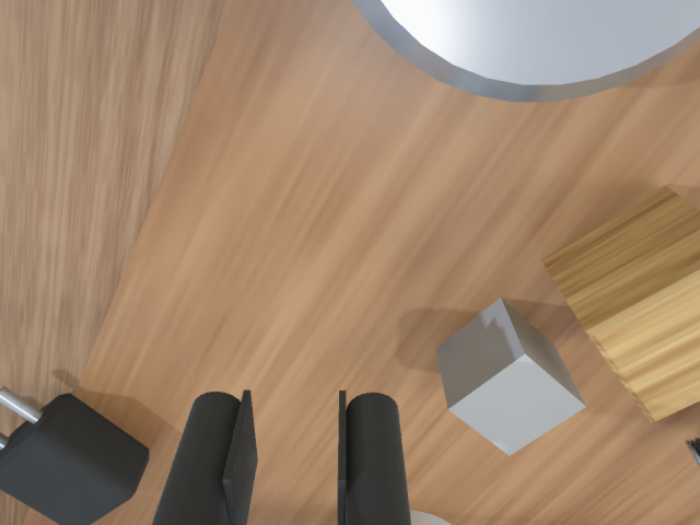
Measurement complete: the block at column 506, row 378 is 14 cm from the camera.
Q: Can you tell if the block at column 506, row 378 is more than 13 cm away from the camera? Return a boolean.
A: true
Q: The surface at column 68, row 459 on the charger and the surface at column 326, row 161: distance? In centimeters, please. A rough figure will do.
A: approx. 12 cm
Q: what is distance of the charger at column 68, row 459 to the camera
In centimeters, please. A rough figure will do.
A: approx. 16 cm
